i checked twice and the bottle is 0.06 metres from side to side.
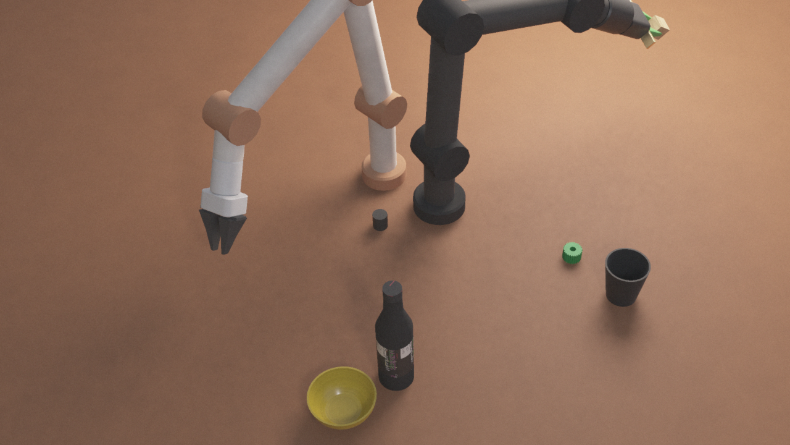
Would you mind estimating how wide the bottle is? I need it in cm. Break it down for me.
Physical size ≈ 6.0 cm, as given
There's nothing to calculate: the width is 6.0 cm.
